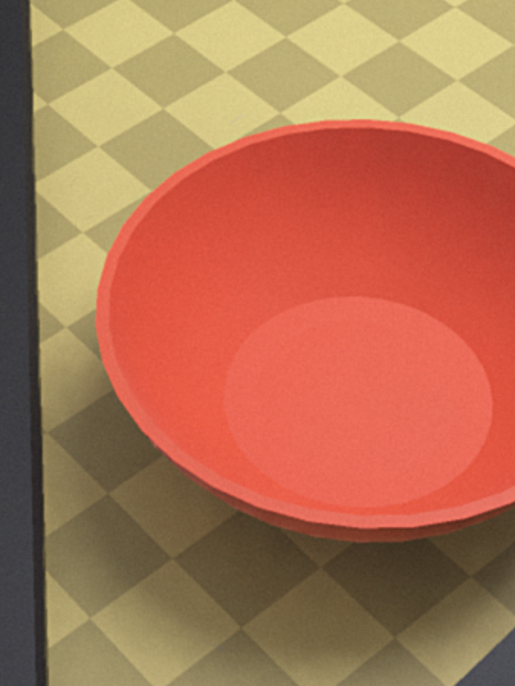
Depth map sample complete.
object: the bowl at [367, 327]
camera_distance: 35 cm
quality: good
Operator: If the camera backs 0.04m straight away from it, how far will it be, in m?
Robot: 0.39m
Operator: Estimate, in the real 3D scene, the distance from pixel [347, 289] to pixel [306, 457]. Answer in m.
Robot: approximately 0.044m
